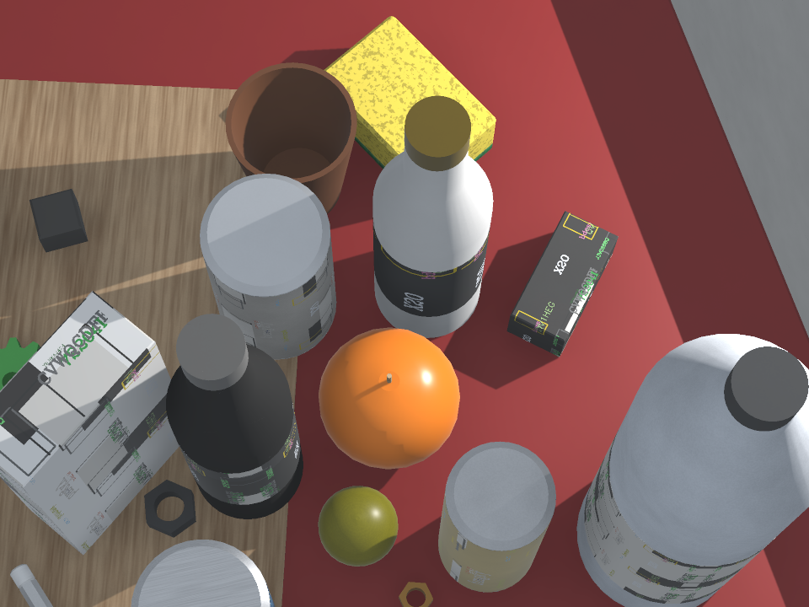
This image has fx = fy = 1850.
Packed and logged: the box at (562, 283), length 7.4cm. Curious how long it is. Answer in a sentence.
The answer is 7.4cm.
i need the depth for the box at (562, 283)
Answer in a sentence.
The depth is 101.6cm.
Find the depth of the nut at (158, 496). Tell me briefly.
99.7cm from the camera.
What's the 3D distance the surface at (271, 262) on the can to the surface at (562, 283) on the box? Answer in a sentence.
I get 18cm.
